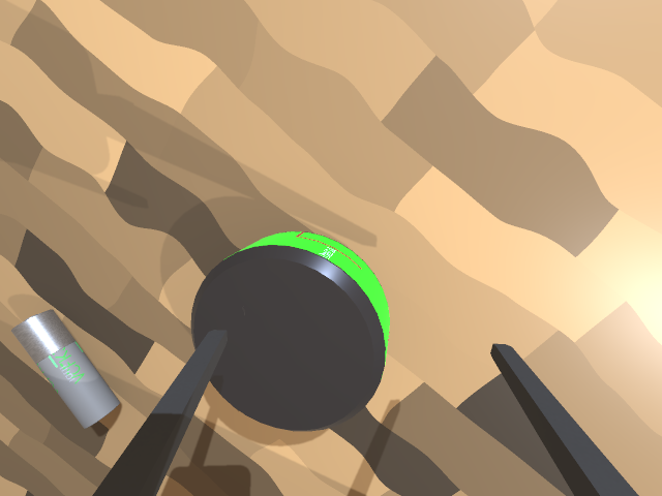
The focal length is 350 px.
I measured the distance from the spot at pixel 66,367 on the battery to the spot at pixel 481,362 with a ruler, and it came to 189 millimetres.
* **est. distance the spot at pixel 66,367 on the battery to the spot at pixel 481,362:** 189 millimetres
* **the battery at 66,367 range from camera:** 168 millimetres
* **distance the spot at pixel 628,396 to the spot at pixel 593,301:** 39 millimetres
